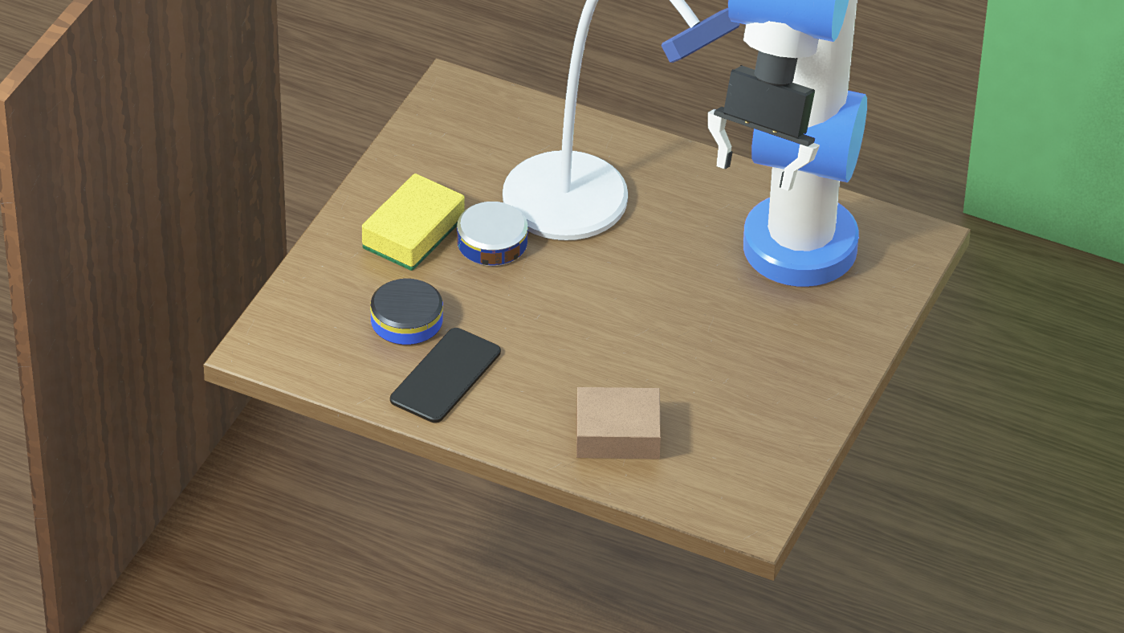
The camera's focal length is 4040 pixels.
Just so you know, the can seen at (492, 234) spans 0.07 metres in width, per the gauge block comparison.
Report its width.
0.07 metres.
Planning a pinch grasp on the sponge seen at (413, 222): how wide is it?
0.07 metres.
